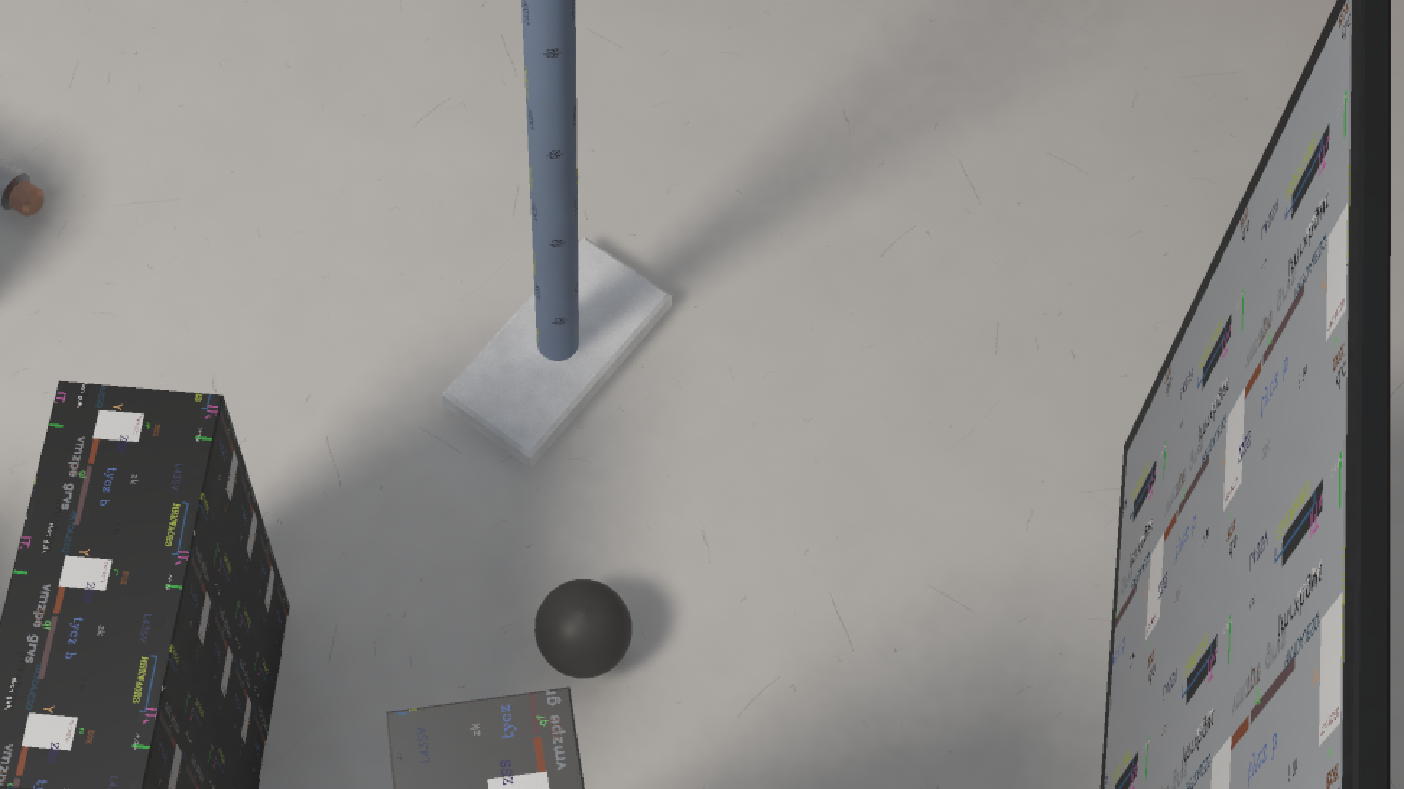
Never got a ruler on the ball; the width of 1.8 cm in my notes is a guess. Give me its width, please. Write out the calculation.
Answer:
Depth ≈ 95.2 cm
Endpoints: (535, 629), (630, 629)
Apparent span = 630 − 535 = 95 px
Focal length ≈ 2200 px
Actual span = depth × apparent span / focal length = 95.2 × 95 / 2200 = 4.1 cm
